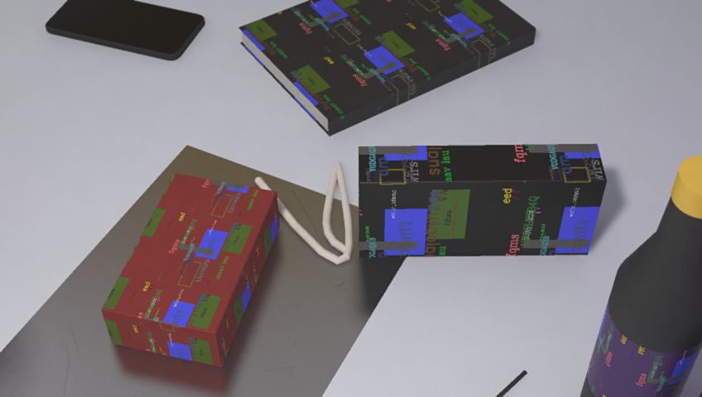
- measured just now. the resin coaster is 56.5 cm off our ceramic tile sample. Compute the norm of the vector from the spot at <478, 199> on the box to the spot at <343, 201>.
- Looks like 13 cm.
